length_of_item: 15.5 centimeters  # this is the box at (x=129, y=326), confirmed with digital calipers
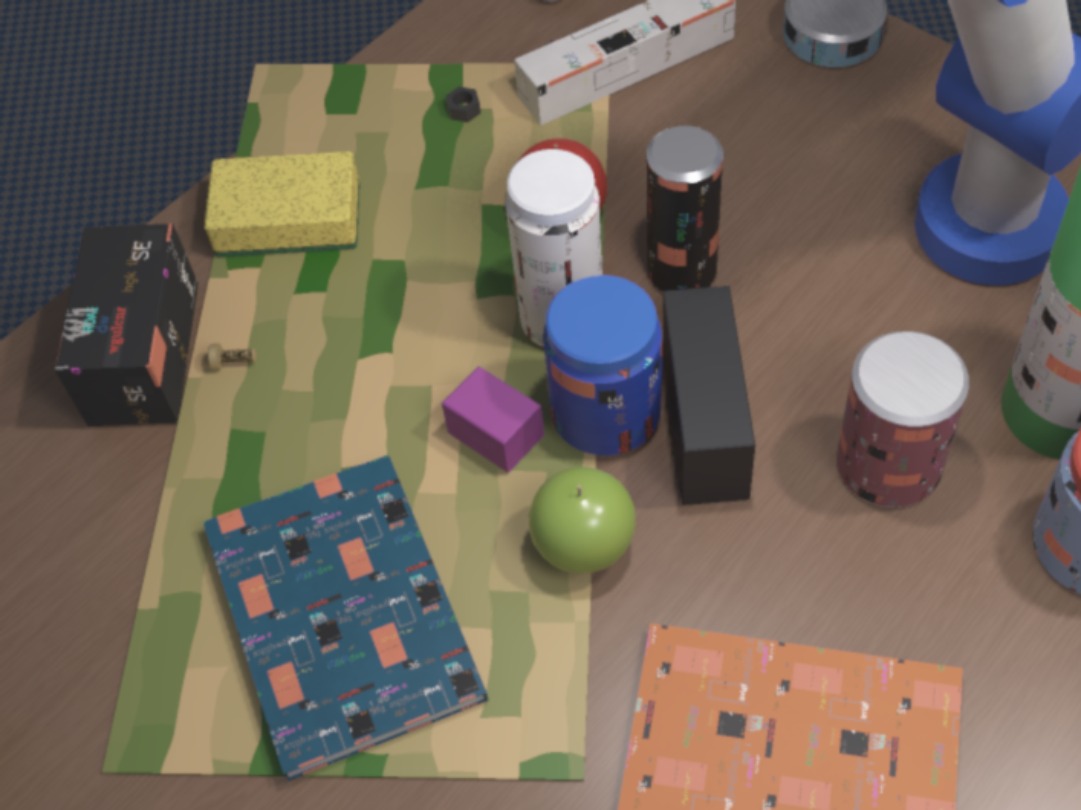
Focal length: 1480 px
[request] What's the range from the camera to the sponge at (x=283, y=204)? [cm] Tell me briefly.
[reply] The depth of the sponge at (x=283, y=204) is 119.8 centimeters.
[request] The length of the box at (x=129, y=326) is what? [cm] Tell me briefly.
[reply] The span of the box at (x=129, y=326) along its longest direction is 15.5 centimeters.
